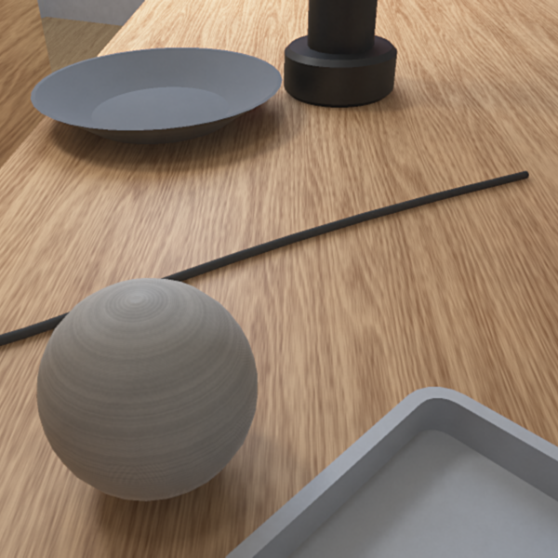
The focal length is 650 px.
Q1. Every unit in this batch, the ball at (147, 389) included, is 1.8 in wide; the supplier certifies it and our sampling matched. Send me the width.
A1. 1.8 in

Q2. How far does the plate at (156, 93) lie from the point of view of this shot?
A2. 14.6 in

